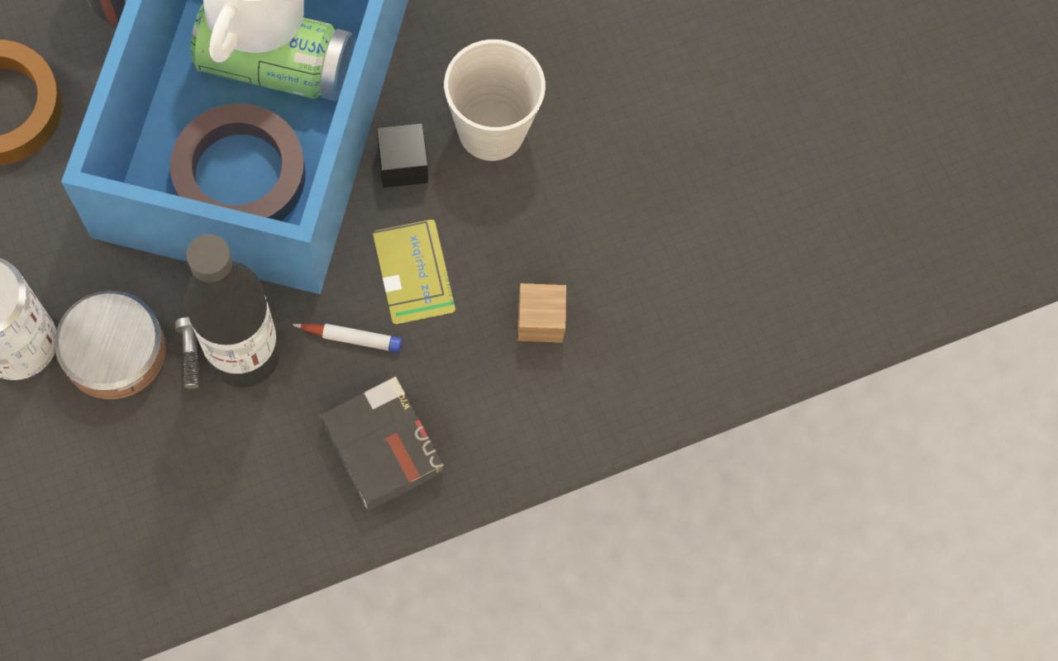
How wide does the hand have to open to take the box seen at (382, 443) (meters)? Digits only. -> 0.07
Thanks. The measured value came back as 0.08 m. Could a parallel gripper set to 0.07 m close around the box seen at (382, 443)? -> no
